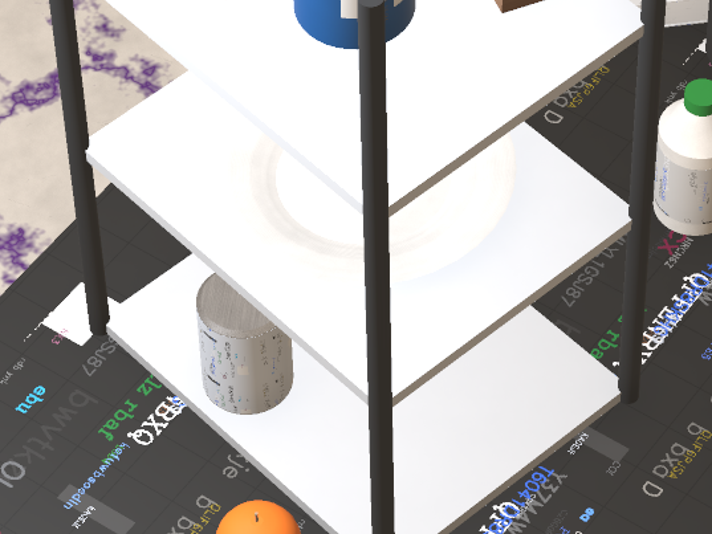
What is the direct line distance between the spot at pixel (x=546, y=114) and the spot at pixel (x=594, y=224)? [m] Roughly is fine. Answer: 0.4 meters
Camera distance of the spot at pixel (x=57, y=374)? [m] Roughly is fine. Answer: 3 meters
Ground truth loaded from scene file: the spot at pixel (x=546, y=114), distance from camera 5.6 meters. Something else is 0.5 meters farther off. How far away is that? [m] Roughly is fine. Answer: 6.1 meters
